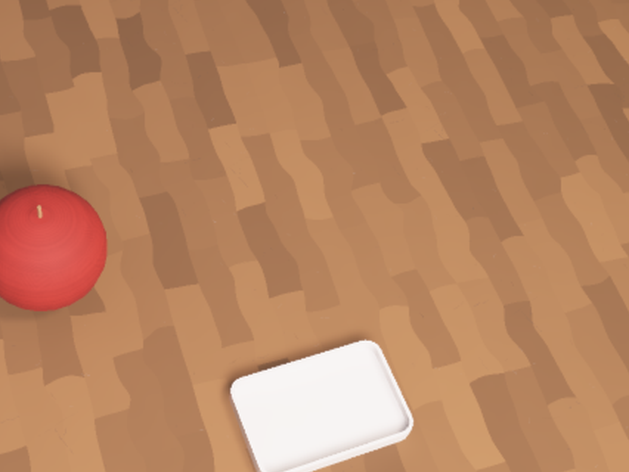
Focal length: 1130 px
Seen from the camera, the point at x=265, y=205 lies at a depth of 79.2 cm.
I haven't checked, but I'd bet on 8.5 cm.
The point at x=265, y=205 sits 79.2 cm from the camera.
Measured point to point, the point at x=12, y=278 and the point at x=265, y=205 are 19.4 cm apart.
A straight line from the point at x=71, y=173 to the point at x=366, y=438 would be 27.4 cm long.
